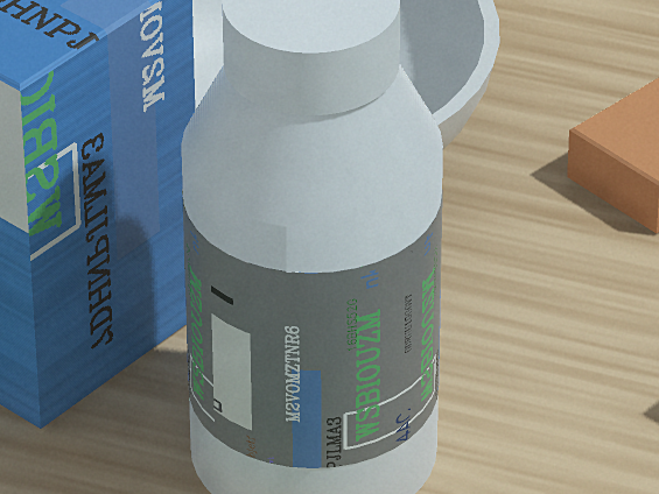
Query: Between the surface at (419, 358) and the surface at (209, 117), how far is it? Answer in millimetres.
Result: 60 millimeters
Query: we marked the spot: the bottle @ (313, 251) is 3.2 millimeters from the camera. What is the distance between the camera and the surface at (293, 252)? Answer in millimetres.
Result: 692 millimeters
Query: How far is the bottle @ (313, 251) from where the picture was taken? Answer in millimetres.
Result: 3.2 millimeters can't be right. It looks like about 692 millimeters.
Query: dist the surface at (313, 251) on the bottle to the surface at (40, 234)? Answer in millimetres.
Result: 60 millimeters
